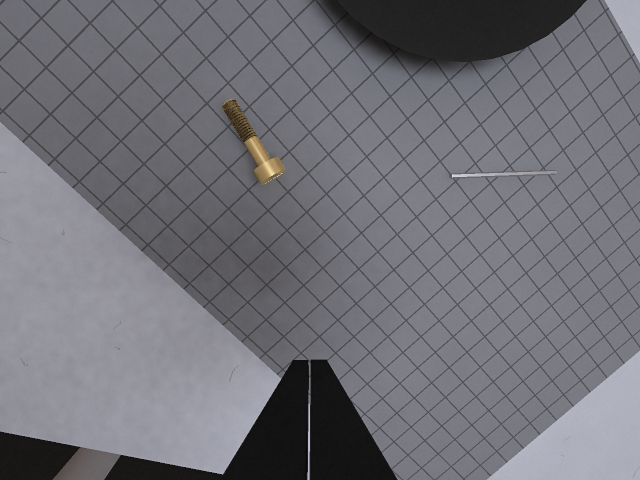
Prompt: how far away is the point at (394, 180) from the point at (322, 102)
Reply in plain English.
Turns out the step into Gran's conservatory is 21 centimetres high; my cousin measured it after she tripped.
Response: approx 7.1 centimetres

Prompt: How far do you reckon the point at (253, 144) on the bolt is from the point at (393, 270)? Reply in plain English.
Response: My estimate is 12.8 centimetres.

